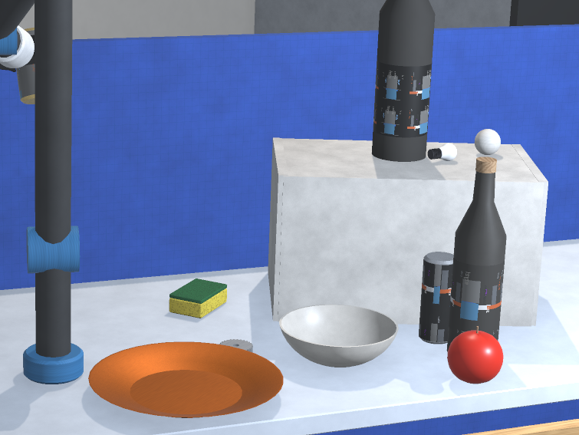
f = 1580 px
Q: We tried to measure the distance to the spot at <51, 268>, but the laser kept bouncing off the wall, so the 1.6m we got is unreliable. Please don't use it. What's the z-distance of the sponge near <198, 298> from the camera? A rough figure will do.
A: Looks like 2.5m.
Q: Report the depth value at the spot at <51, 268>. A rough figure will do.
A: Somewhere near 2.2m.
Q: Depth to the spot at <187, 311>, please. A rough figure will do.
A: Roughly 2.5m.
